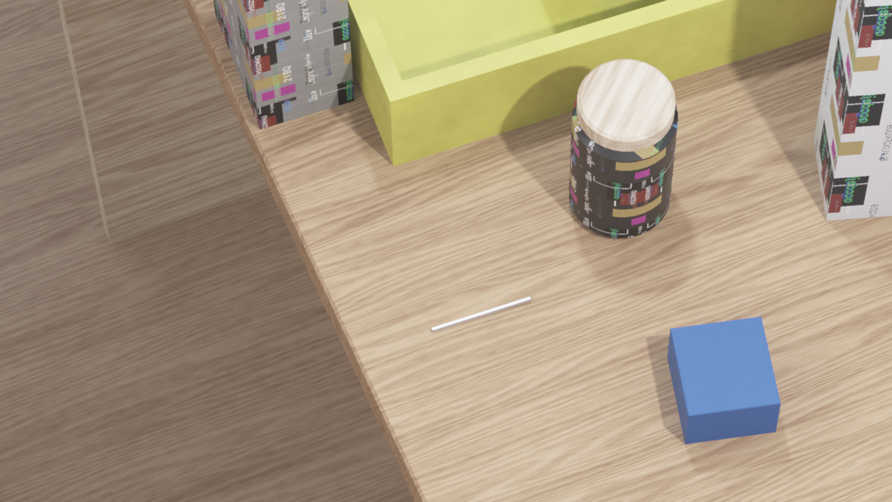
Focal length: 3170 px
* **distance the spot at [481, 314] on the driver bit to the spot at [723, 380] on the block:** 0.16 meters
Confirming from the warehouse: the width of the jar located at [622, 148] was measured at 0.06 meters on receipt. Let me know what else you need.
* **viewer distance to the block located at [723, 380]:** 1.81 meters
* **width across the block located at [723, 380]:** 0.06 meters
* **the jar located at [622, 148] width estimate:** 0.06 meters
